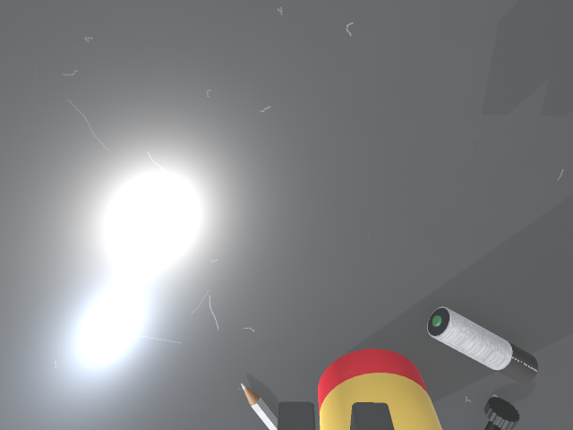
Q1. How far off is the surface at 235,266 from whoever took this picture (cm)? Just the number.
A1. 17.2

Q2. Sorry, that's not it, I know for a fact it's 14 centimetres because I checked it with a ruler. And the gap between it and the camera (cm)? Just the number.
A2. 14

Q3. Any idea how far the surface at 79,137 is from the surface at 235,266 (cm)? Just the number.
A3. 6.5

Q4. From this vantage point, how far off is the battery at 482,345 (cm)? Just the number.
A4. 13.8

